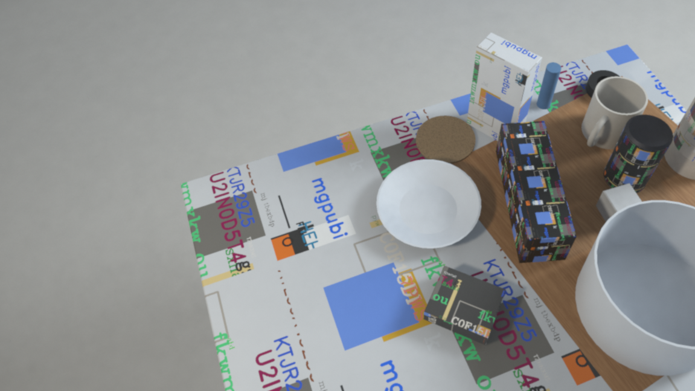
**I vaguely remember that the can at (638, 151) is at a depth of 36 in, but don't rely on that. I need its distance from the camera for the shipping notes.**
roughly 33 in

